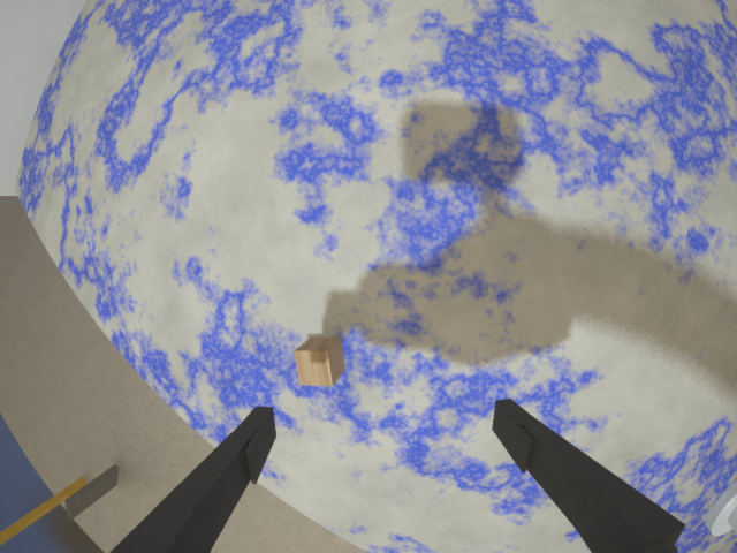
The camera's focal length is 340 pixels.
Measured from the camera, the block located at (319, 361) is 8.9 inches away.
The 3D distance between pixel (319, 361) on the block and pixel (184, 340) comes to 6.1 inches.
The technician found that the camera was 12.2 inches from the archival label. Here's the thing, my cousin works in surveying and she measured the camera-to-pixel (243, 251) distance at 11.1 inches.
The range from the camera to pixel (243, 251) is 11.1 inches.
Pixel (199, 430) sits 13 inches from the camera.
